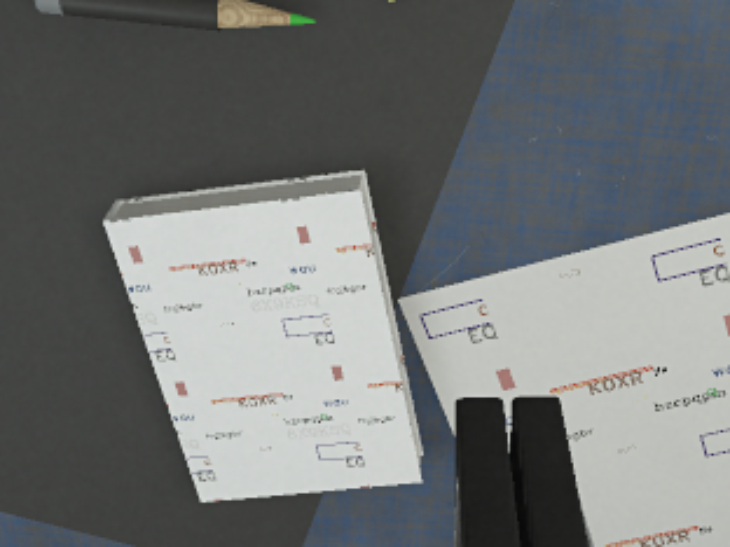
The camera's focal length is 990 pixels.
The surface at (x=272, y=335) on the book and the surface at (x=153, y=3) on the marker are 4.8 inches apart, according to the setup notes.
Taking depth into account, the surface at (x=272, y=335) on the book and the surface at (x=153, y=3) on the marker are 4.8 inches apart.
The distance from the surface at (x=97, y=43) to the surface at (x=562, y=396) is 8.2 inches.
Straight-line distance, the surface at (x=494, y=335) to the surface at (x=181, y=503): 6 inches.
